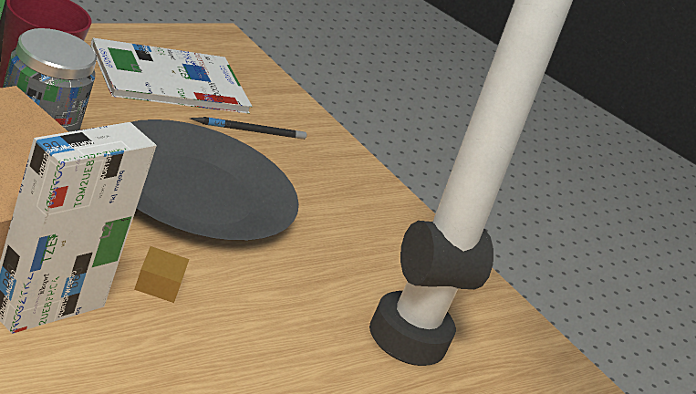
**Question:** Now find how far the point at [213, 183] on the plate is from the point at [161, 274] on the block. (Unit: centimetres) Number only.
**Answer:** 22.2

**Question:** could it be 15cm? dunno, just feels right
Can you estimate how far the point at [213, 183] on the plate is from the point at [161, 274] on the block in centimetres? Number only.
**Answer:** 22.2

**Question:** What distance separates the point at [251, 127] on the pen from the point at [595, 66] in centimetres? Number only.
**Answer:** 276.9

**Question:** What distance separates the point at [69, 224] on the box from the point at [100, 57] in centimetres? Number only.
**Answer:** 51.3

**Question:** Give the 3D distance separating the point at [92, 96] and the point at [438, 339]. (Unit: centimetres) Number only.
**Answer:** 50.2

